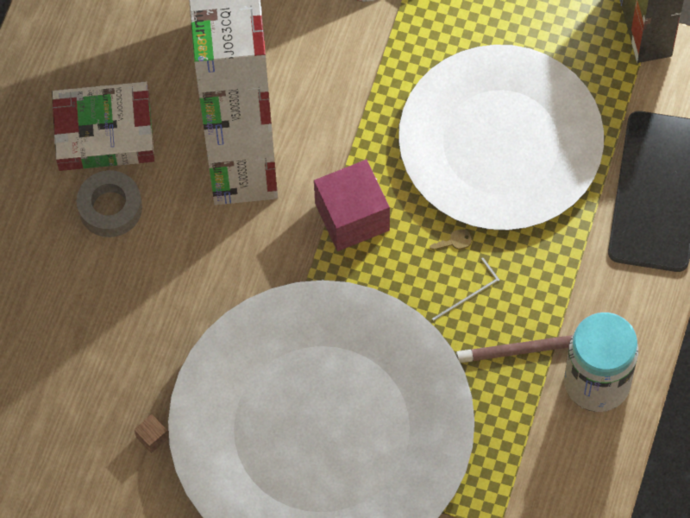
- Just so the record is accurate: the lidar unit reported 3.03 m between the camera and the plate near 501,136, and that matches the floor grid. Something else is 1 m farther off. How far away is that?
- It works out to 4.03 m.
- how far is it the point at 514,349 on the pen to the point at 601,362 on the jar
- Straight line: 0.14 m.
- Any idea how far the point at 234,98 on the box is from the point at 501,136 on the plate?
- I get 0.38 m.
